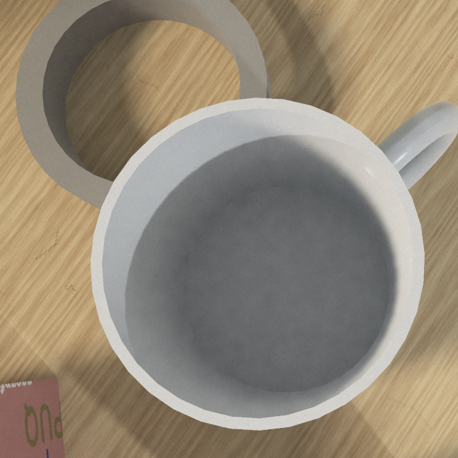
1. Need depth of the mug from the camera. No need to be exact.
Around 30 cm
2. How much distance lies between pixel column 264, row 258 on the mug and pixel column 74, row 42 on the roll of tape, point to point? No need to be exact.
Around 12 cm
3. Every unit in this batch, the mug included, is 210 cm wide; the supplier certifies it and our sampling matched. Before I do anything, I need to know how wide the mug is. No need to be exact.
That 210 cm doesn't fit this picture. I'd estimate 9 cm.
